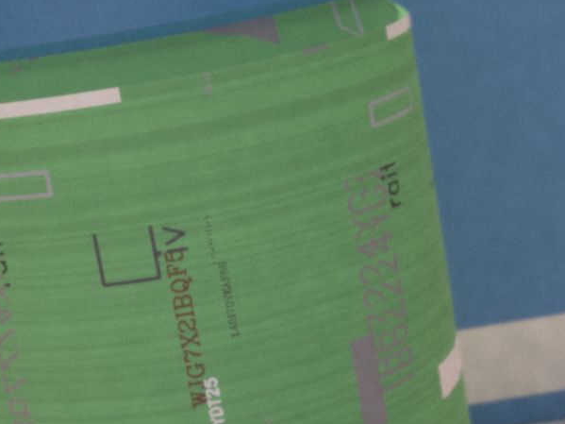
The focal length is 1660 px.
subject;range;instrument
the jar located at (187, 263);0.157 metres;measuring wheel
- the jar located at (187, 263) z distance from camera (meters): 0.157
